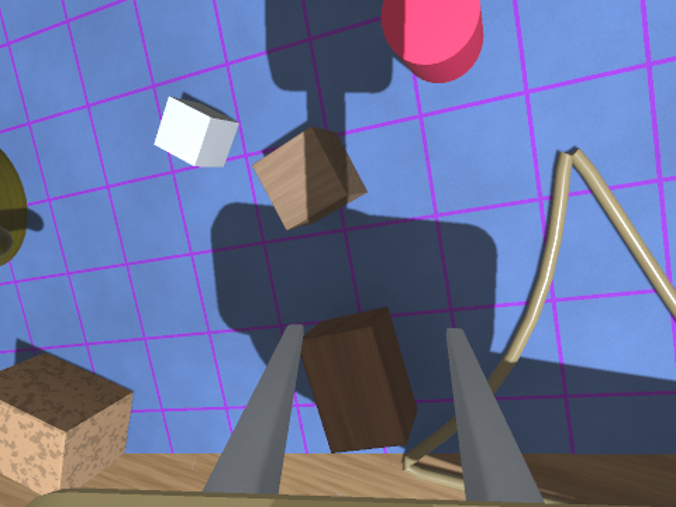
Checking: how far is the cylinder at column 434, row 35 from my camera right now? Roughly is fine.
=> About 15 cm from the camera.
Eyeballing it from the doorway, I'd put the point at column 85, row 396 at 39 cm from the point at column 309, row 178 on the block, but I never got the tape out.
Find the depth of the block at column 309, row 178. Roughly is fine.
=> Maybe 18 cm.
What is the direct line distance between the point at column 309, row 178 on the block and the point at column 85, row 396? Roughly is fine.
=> Estimated: 18 cm.
